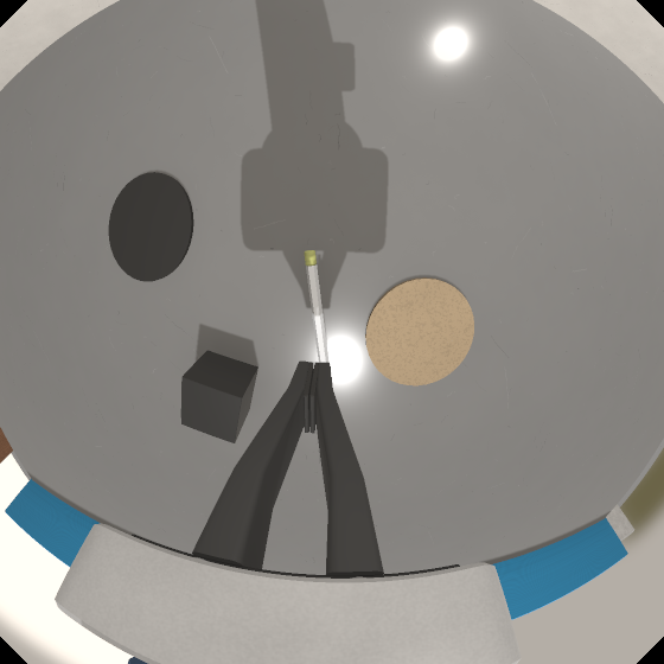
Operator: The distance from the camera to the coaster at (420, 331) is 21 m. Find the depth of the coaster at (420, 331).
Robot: It looks closer to 21.4 centimetres, so I'd double-check that 21 m.
